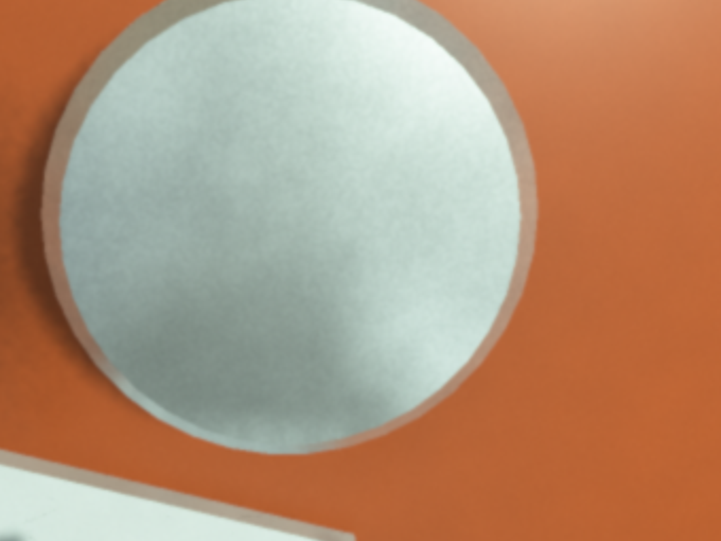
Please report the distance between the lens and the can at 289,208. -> 145 millimeters.
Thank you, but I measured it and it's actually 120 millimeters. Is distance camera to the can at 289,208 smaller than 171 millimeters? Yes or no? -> Yes.
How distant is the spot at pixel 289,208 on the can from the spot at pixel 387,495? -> 71 millimeters.
